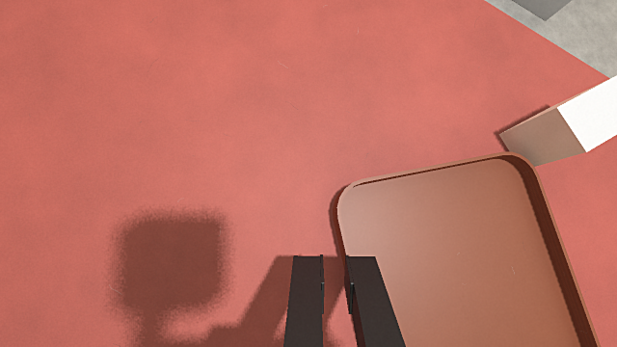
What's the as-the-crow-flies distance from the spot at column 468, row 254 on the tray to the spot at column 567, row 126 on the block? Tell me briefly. Looks like 88 millimeters.
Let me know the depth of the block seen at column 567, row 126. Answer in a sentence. That's 164 millimeters.
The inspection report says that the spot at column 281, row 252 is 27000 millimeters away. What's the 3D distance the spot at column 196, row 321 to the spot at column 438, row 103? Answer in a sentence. My estimate is 197 millimeters.
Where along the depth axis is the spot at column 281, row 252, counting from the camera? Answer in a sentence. I think there's been a mix-up: it looks like 173 millimeters, not 27000 millimeters.
